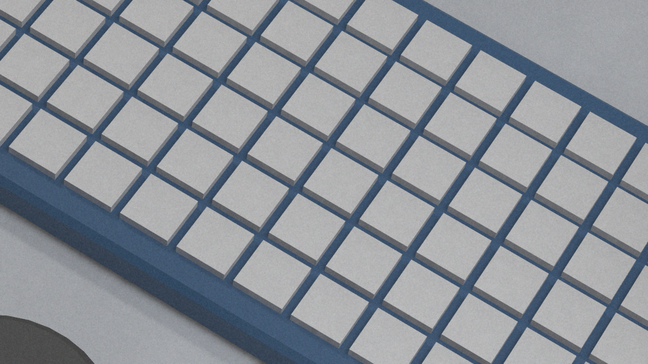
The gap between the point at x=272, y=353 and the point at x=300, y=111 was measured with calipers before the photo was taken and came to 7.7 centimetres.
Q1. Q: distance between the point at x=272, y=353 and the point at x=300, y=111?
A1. According to the information above, 7.7 centimetres.

